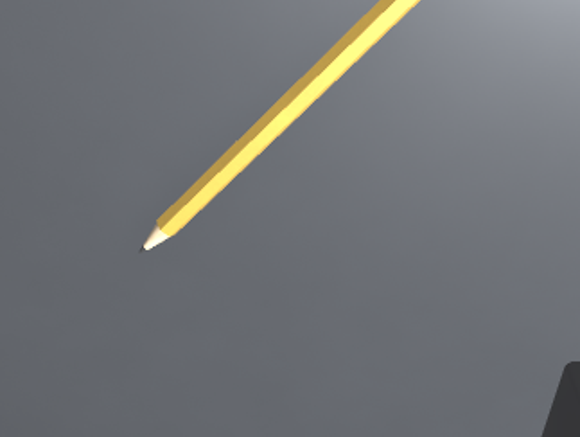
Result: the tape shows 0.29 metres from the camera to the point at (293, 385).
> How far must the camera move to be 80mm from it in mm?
210mm
